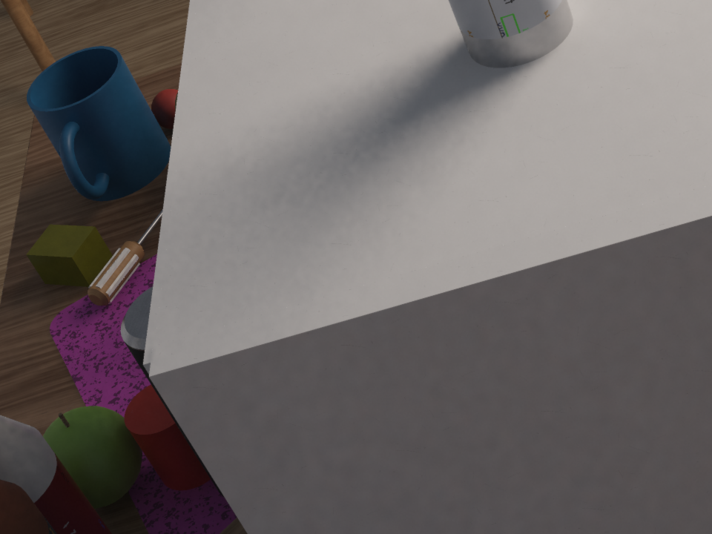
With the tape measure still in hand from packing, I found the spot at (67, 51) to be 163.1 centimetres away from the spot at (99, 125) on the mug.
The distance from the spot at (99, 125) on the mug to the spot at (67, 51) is 163.1 centimetres.
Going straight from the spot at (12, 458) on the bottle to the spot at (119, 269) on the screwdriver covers 25.4 centimetres.
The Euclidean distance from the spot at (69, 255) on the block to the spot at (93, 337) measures 5.9 centimetres.
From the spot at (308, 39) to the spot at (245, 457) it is 18.9 centimetres.
